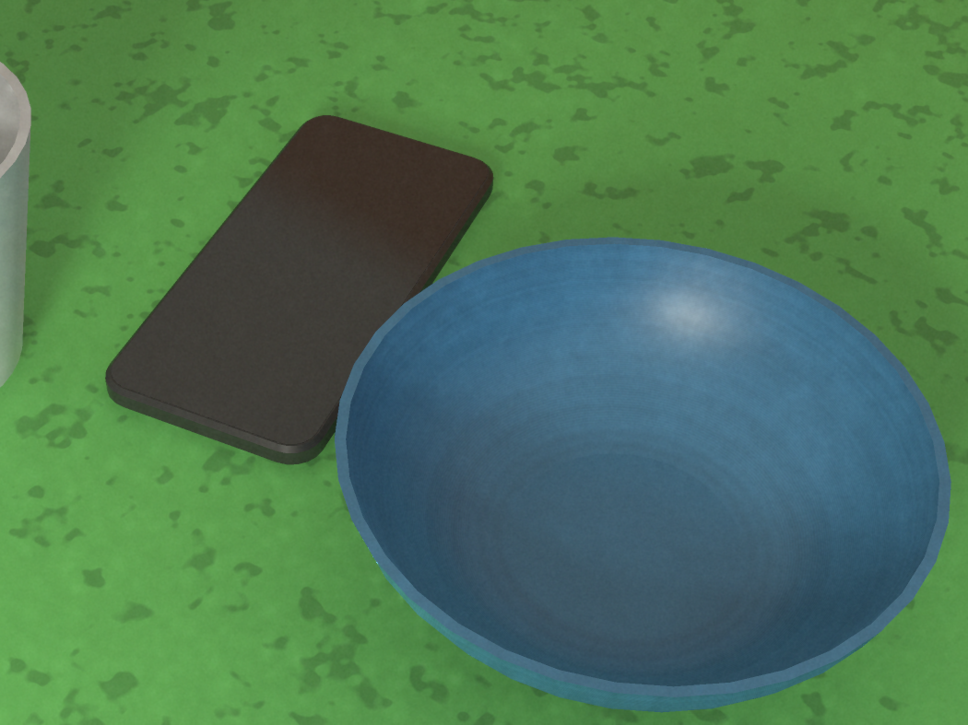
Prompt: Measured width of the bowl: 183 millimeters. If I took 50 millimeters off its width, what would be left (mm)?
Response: 133 millimeters

